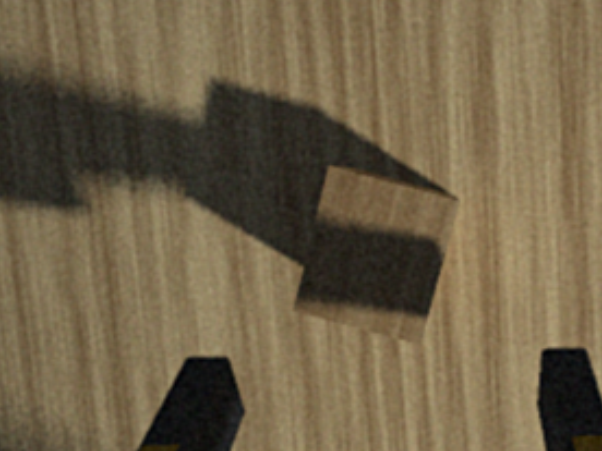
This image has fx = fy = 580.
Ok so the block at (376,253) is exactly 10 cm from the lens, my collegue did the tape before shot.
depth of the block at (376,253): 10 cm
